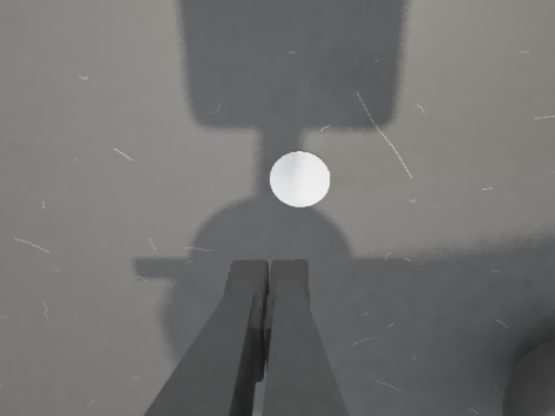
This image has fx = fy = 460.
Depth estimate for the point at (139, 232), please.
7 in from the camera.
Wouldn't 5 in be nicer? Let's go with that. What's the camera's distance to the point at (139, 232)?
I'd say 7 in.
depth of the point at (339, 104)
6 in from the camera.
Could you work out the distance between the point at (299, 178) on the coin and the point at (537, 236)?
About 4 in apart.
